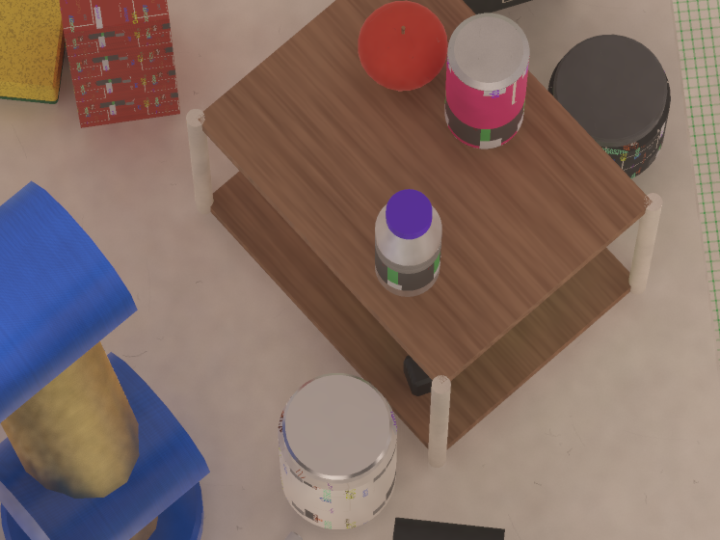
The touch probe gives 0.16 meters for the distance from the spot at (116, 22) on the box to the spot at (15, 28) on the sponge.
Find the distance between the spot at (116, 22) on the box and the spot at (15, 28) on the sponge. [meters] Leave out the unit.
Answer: 0.16
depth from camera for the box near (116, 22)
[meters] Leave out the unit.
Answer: 2.67
